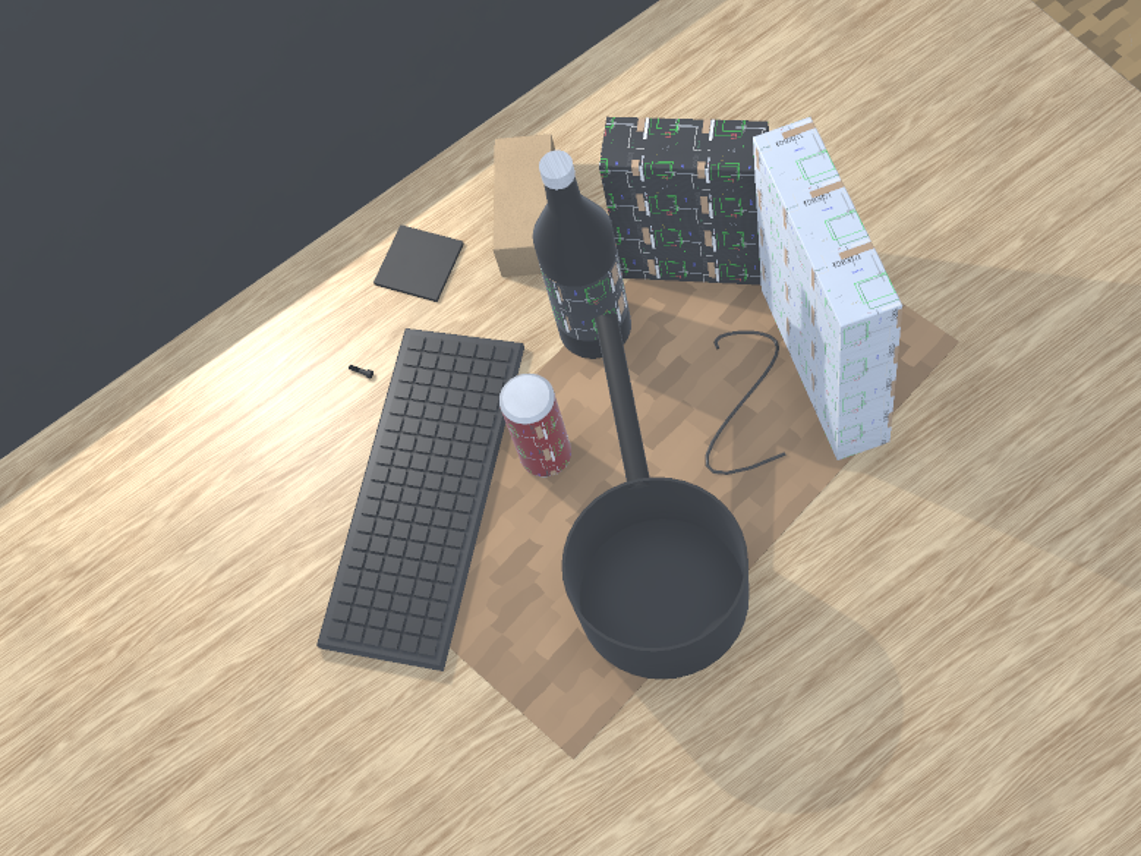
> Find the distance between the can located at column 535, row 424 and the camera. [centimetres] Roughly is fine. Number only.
160
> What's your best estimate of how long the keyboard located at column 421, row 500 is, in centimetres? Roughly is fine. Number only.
36
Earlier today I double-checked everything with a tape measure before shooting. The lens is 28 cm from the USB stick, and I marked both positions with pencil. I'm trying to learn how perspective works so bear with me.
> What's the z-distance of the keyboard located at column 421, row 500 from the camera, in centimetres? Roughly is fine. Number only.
171
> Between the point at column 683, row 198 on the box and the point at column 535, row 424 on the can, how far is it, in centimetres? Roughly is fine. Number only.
26
